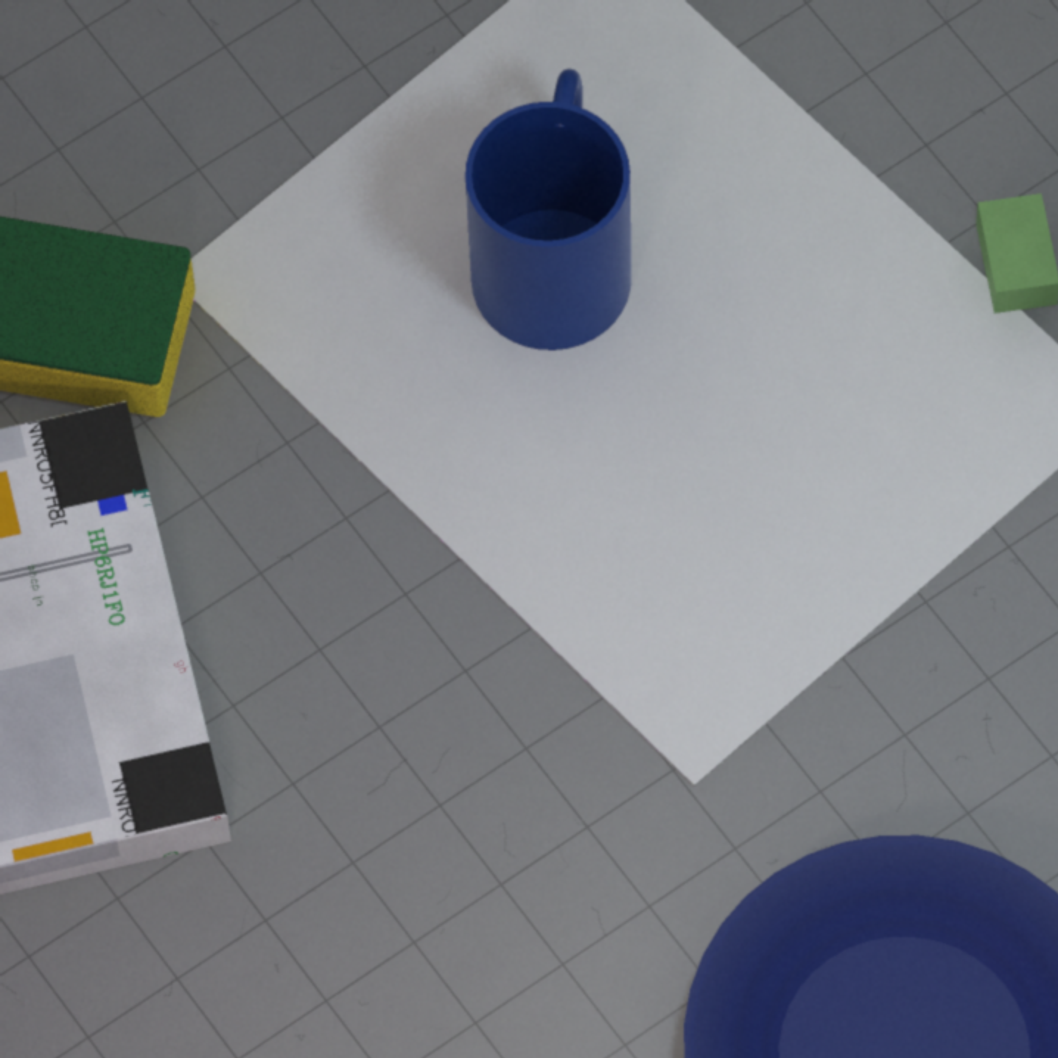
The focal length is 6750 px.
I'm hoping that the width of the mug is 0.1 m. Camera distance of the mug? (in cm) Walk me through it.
Actual span ≈ 7.1 cm
Opposite edges: (468, 210), (630, 208)
Apparent span = √((630 - 468)² + (210 - 208)²) = 162 px
Distance from the camera = focal length · actual span / apparent span = 6750 · 7.1 / 162 = 295.8 cm
